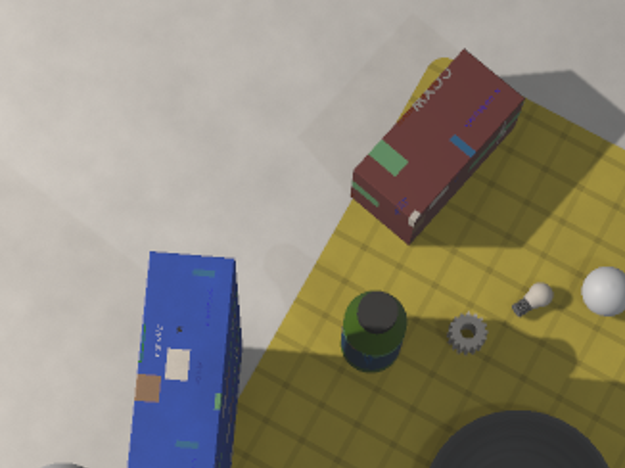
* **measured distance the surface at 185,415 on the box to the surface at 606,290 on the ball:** 0.43 m
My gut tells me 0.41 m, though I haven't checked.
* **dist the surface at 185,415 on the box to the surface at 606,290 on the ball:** 0.43 m
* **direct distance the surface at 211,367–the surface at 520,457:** 0.38 m
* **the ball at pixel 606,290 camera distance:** 1.64 m
